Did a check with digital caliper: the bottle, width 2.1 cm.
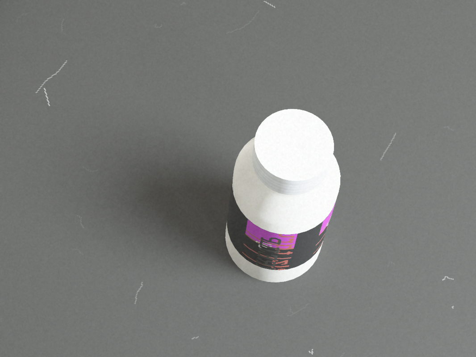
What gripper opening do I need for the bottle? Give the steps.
Real span = 2.1 cm (from the question)
There's nothing to calculate: the width is 2.1 cm.
